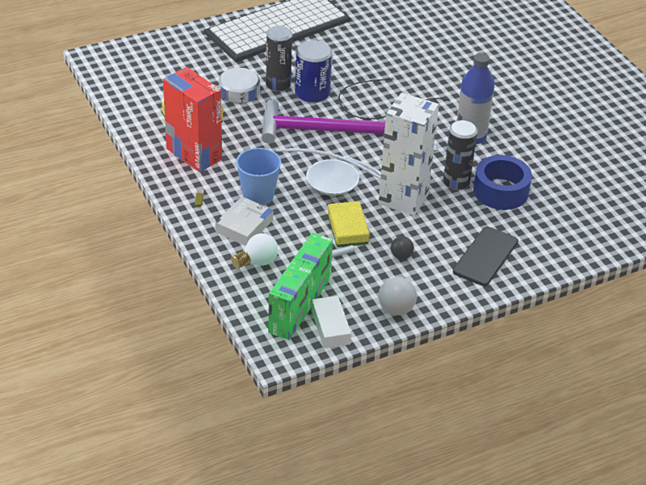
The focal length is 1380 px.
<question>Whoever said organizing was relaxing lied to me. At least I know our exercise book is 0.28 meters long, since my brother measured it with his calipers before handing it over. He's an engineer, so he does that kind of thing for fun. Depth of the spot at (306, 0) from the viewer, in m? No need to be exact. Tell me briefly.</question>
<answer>About 3.1 meters.</answer>
